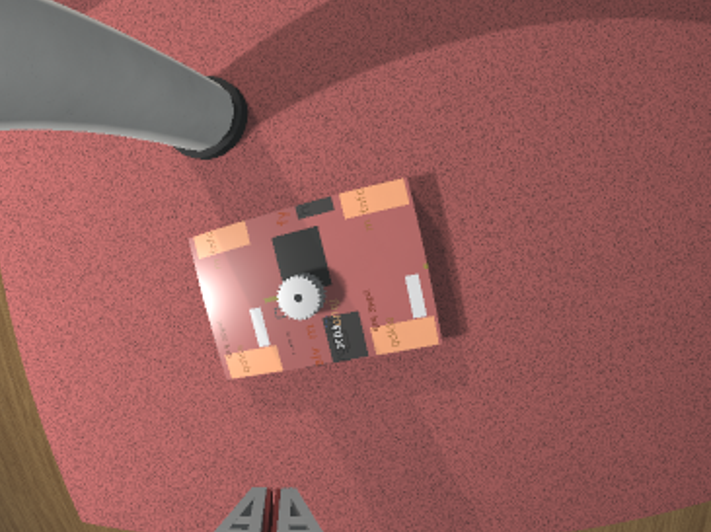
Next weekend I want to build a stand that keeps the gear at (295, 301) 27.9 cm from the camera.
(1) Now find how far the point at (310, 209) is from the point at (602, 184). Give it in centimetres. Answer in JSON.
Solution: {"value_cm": 28.3}
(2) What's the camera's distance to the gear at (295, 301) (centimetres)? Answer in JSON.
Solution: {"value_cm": 38.7}
